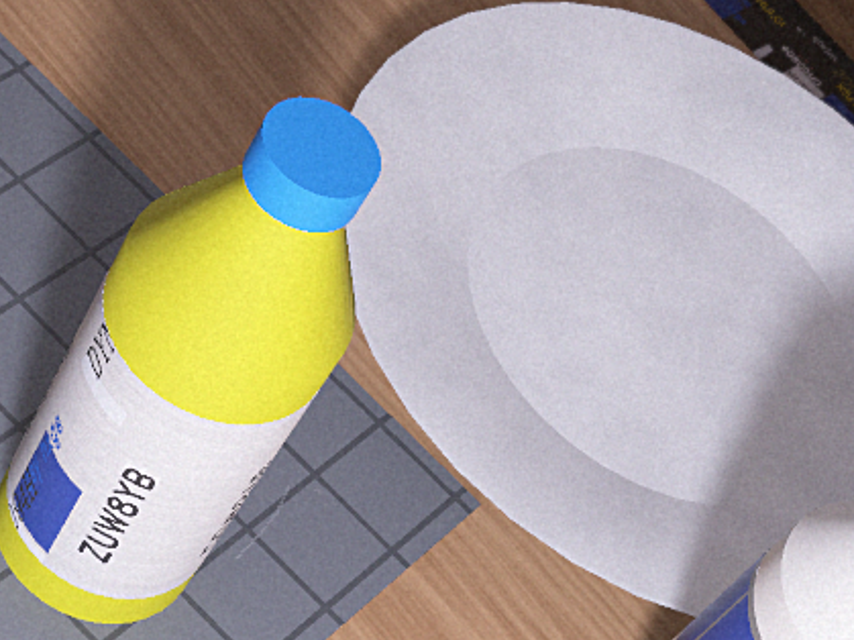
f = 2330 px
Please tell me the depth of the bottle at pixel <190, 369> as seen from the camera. It's 57 centimetres away.
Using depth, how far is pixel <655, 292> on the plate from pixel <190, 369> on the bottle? Around 29.3 centimetres, point to point.
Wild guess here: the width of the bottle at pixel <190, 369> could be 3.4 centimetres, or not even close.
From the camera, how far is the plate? 80.9 centimetres.
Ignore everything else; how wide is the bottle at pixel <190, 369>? Something like 6.1 centimetres.
